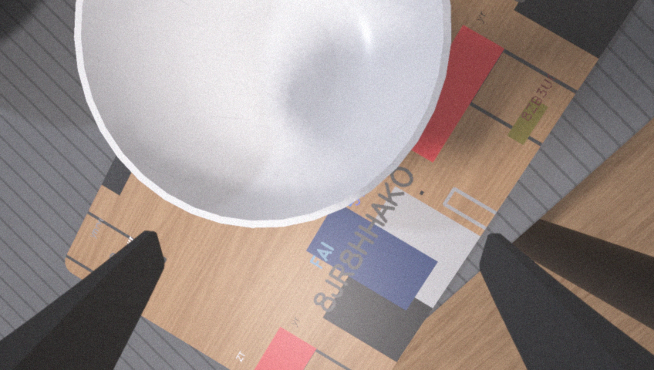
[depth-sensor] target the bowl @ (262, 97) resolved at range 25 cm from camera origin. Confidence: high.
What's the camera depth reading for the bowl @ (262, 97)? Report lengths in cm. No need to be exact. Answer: 25 cm
